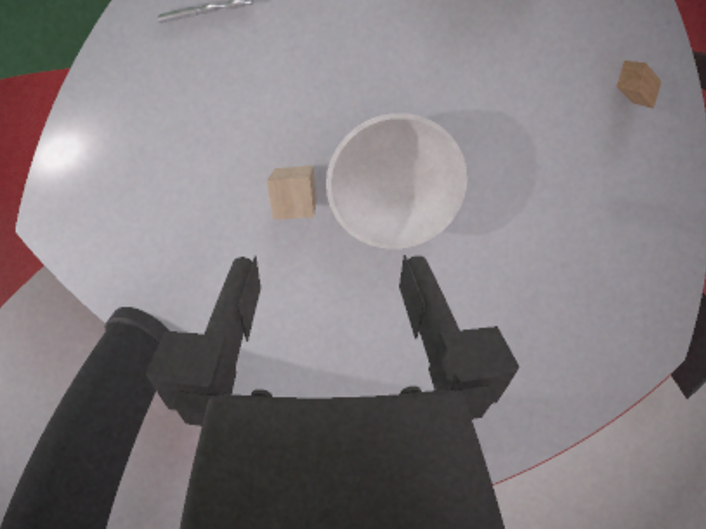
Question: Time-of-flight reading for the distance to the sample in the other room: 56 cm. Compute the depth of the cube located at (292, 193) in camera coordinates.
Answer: about 18.5 cm

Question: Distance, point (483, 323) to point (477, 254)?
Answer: about 8.4 cm

